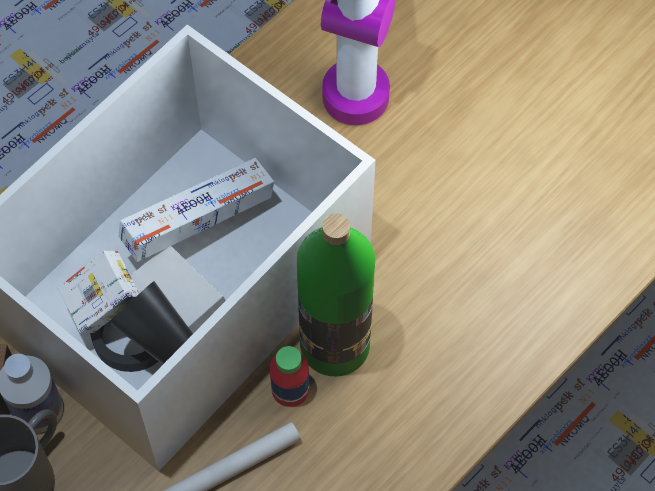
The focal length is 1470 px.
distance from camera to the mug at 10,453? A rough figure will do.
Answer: 178 cm.
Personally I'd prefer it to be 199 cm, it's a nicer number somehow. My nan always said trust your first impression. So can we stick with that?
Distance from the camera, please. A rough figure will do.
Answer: About 178 cm.
